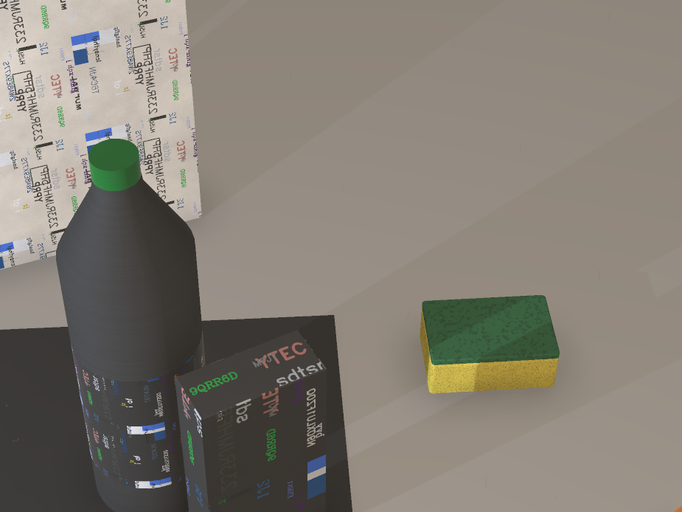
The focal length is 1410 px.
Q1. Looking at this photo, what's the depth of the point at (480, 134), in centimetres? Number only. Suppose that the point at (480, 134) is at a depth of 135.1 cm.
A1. 135.1

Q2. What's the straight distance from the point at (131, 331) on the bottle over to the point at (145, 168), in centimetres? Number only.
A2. 33.7

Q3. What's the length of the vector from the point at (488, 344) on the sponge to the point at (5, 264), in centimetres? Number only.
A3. 42.1

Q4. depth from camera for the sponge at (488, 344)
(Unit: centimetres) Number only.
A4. 110.2

